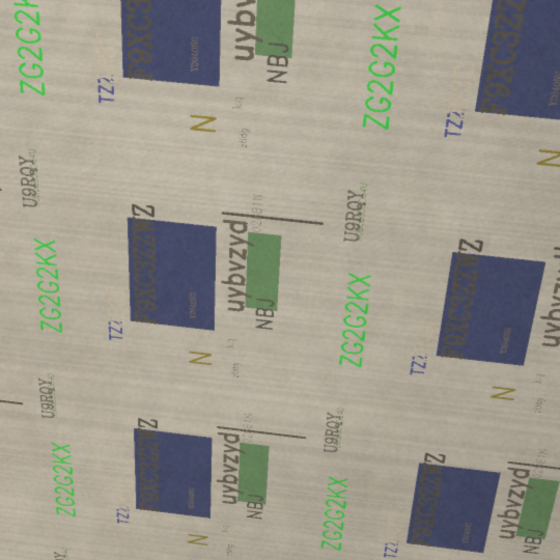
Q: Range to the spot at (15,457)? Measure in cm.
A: ~35.4 centimetres
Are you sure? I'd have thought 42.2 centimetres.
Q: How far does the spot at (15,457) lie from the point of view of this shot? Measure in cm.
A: ~35.4 centimetres
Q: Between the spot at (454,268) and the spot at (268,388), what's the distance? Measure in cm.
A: ~5.2 centimetres
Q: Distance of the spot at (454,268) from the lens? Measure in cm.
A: ~29.9 centimetres
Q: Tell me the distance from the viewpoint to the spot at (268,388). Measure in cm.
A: ~32.8 centimetres
